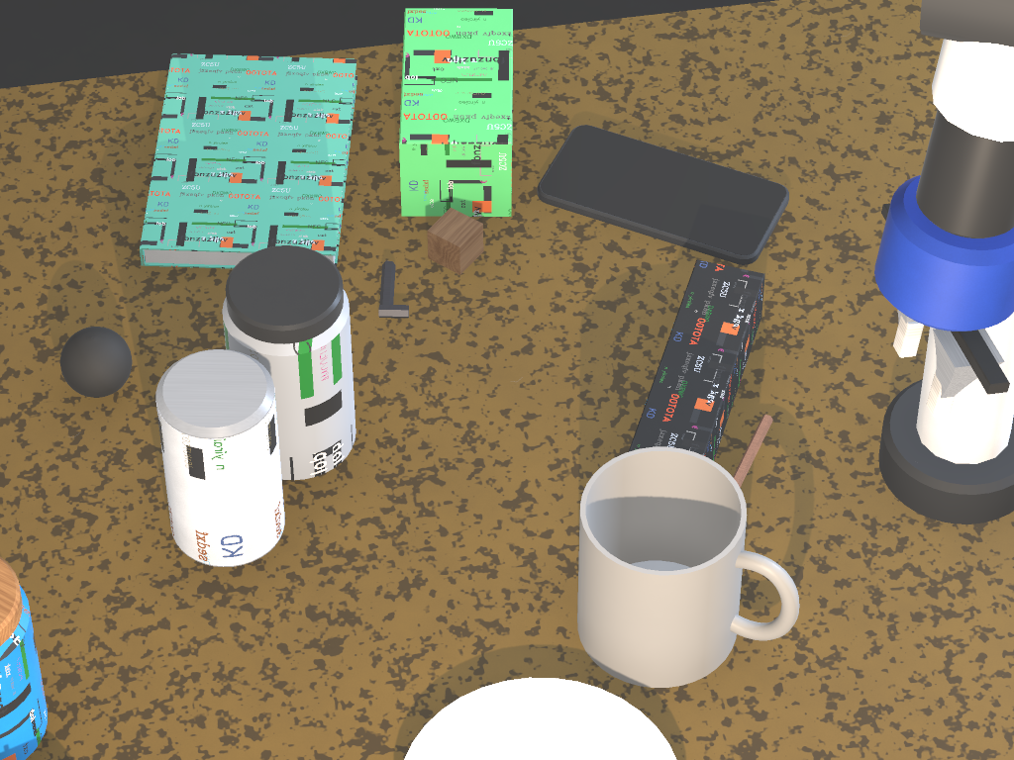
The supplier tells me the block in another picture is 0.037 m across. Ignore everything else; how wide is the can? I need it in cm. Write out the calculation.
Depth: about 188.6 cm
Edges: (164, 462), (279, 453)
Size in the image = sqrt((279 - 164)^2 + (462 - 453)^2) = 115 px
Focal length: about 3360 px
Real size = depth * size in the image / focal length = 188.6 * 115 / 3360 = 6.5 cm
